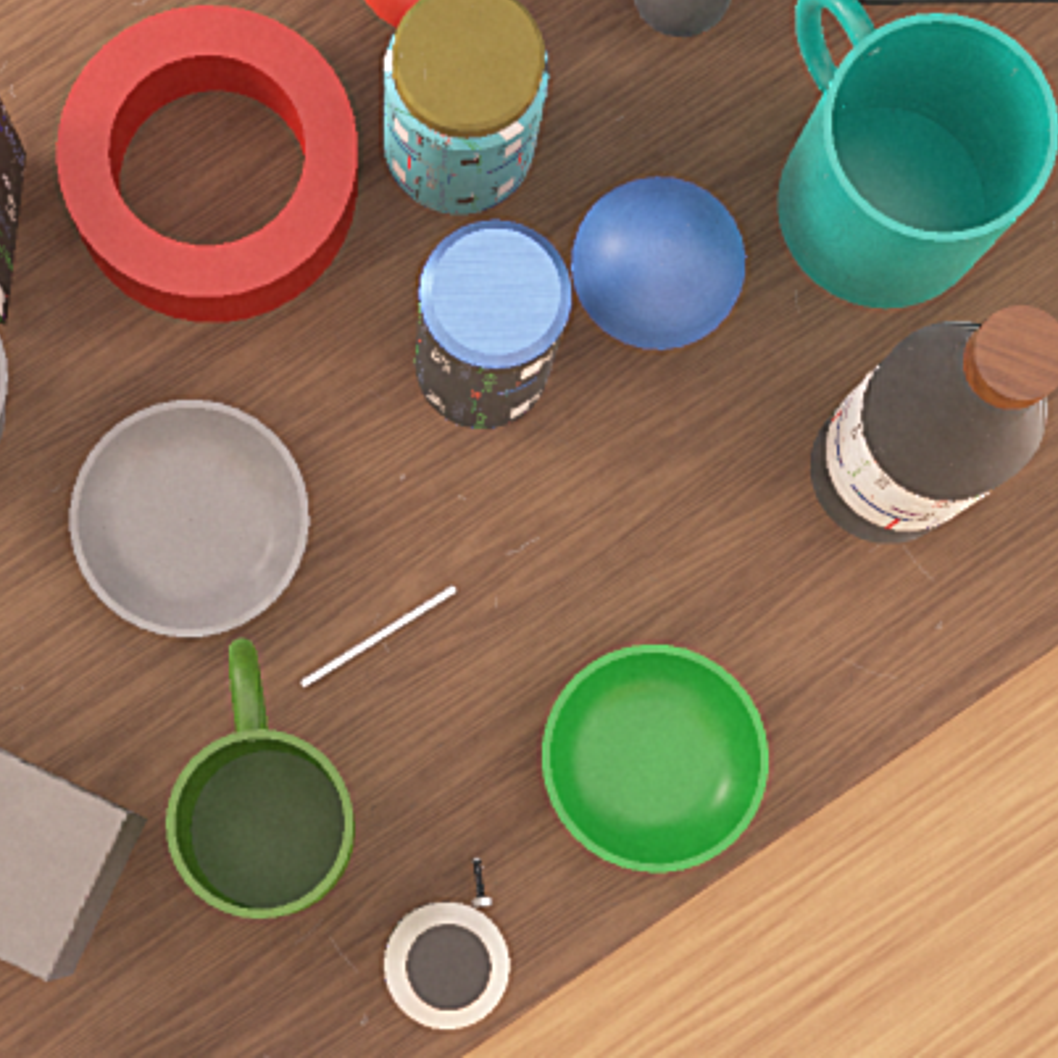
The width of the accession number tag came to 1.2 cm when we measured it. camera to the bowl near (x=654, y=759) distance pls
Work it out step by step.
Physical size ≈ 8.5 cm
Endpoints: (543, 757), (767, 757)
Size in the image = 767 - 543 = 224 px
Focal length ≈ 2730 px
Distance = focal length × physical size / size in the image = 2730 × 8.5 / 224 = 103.6 cm
